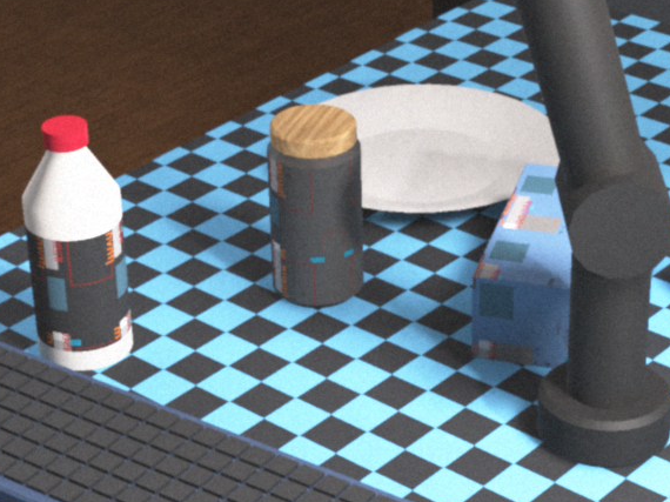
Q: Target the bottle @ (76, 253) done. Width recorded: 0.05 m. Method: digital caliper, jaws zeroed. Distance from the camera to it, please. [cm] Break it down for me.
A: Actual size: about 5.0 cm (as stated)
Edge pixels: (27, 248), (123, 237)
Size in the image = sqrt((123 - 27)^2 + (248 - 237)^2) = 97 px
Focal length: about 2030 px
Depth = focal length * actual size / size in the image = 2030 * 5.0 / 97 = 104.6 cm
